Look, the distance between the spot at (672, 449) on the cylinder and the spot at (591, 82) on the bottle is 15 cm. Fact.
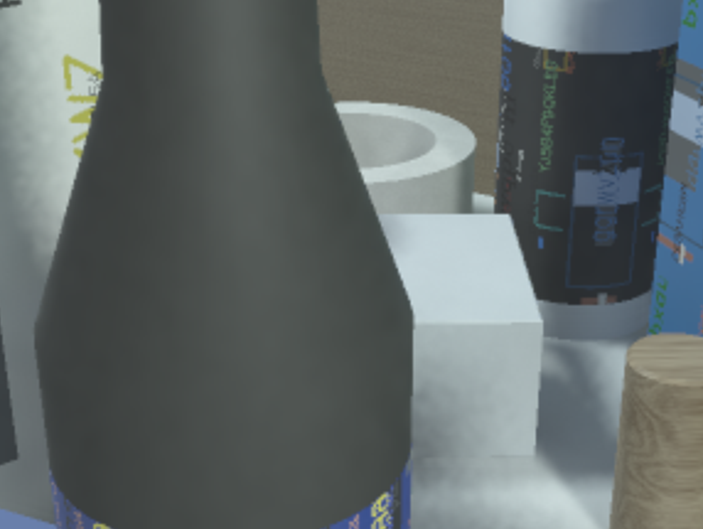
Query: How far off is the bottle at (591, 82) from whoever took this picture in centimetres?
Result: 44.4 cm
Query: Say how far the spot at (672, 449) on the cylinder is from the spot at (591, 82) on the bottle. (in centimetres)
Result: 15 cm
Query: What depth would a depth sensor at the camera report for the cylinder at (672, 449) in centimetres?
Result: 34.3 cm
